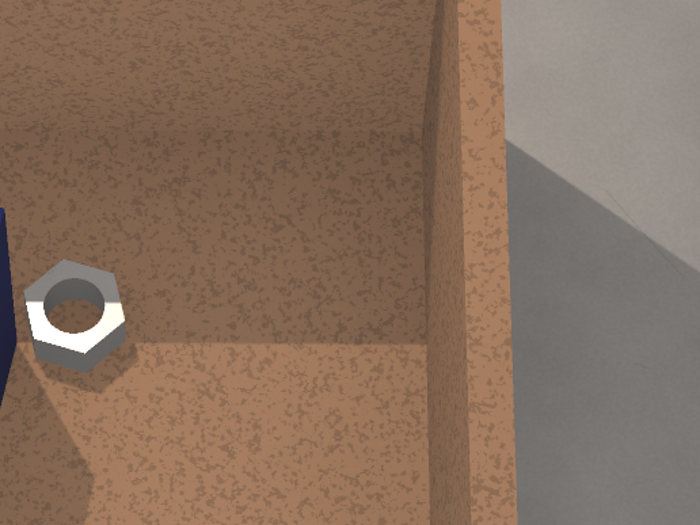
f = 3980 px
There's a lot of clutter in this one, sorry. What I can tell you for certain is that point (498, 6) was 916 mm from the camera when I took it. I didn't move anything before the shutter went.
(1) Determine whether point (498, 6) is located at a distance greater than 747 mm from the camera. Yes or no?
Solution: yes
